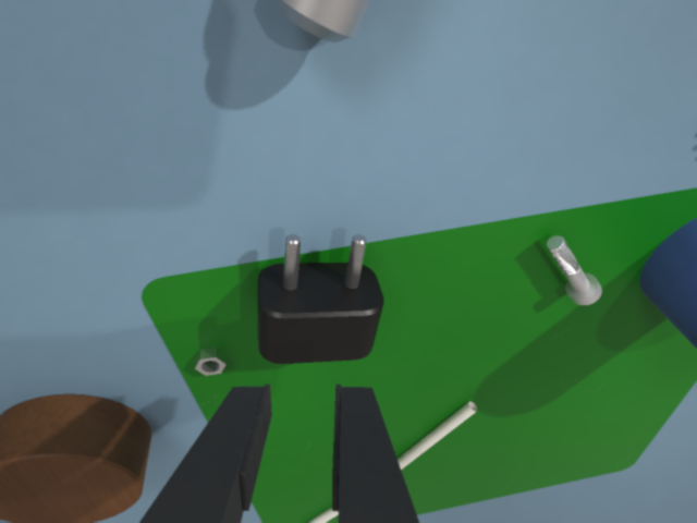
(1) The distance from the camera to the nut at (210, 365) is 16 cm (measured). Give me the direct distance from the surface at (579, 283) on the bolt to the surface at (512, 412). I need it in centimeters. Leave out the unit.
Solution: 10
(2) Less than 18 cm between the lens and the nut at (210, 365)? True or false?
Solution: true
